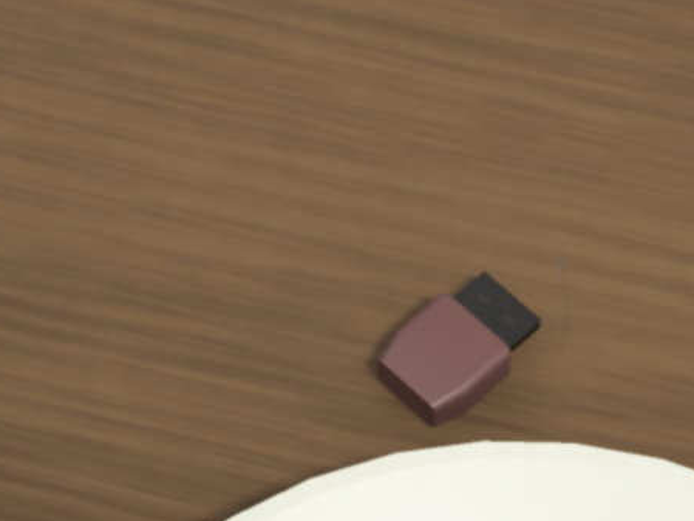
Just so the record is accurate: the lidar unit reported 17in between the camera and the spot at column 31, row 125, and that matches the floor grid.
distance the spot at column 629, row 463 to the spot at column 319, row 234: 3in.
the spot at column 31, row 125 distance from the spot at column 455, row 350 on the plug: 3in.
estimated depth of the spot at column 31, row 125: 17in.
